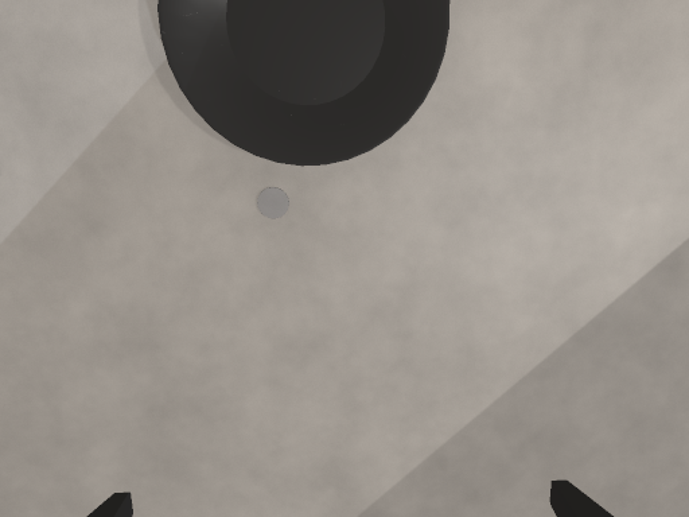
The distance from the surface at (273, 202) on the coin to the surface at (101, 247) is 13.5 centimeters.
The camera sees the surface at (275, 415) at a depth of 45.3 centimeters.
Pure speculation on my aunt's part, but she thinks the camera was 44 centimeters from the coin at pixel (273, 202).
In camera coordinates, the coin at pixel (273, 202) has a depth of 40.2 centimeters.
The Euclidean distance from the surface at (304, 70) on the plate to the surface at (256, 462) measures 32.3 centimeters.
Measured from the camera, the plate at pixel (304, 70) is 37.6 centimeters away.
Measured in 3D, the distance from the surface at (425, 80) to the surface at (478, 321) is 19.3 centimeters.
